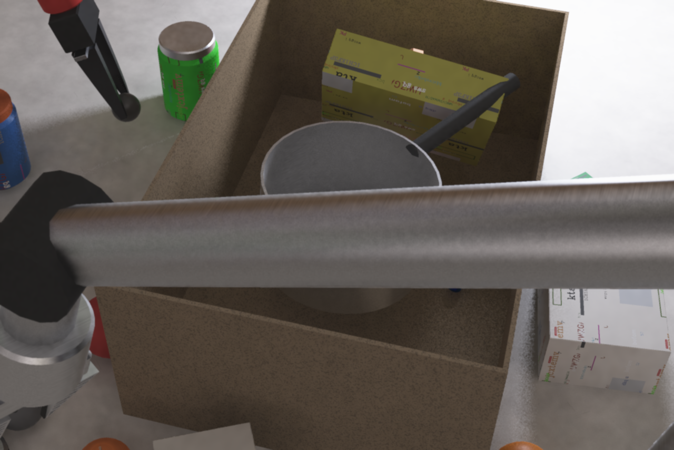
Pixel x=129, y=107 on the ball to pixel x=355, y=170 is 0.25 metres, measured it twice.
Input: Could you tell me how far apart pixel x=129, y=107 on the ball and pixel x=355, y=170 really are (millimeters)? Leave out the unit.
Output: 250
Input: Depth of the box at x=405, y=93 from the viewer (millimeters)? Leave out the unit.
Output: 879
